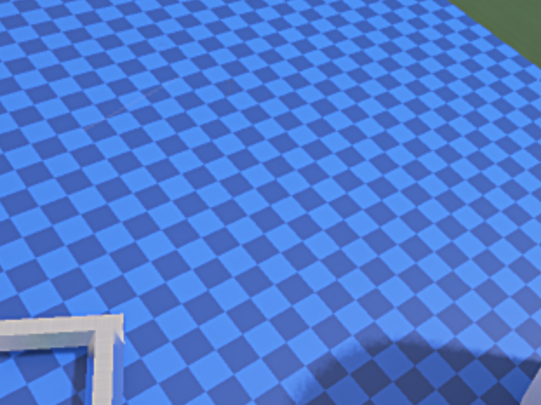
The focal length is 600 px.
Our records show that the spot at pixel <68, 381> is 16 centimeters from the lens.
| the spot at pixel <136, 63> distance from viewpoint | 25.3 centimeters |
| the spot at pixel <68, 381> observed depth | 16 centimeters |
